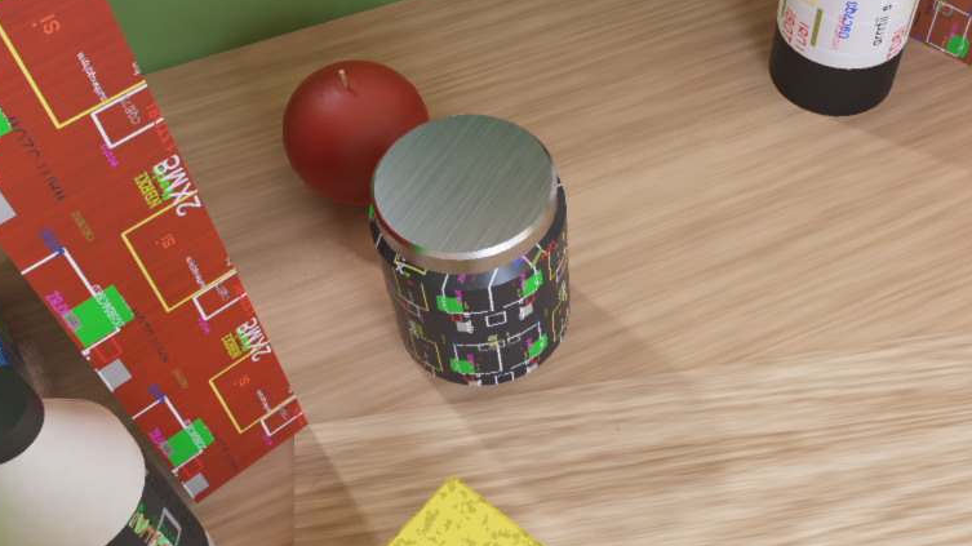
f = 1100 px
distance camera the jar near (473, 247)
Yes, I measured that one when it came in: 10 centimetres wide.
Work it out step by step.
Physical span = 10.0 cm (given)
Opposite edges: (377, 254), (567, 245)
Apparent span = √((567 - 377)² + (254 - 245)²) = 190 px
Depth = focal length × physical span / apparent span = 1100 × 10.0 / 190 = 57.9 cm
